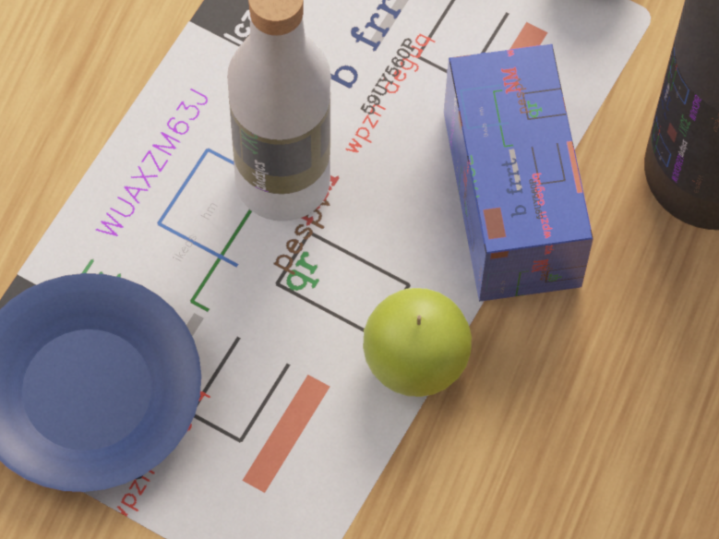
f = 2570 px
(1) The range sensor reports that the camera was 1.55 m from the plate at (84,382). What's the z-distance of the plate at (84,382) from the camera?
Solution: 1.55 m.
